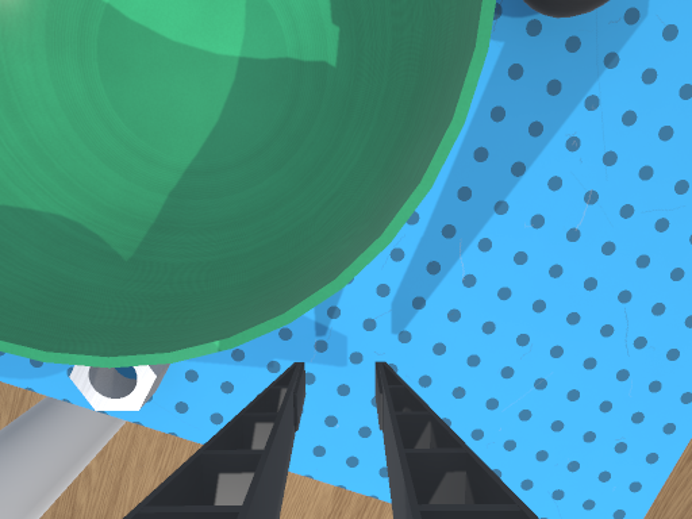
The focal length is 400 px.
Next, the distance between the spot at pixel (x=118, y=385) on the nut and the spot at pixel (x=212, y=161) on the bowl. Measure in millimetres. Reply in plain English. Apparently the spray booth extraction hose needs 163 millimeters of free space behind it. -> The spot at pixel (x=118, y=385) on the nut and the spot at pixel (x=212, y=161) on the bowl are 110 millimeters apart.
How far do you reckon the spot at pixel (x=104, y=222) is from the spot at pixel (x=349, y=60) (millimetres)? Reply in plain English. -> Straight-line distance, the spot at pixel (x=104, y=222) to the spot at pixel (x=349, y=60): 109 millimeters.
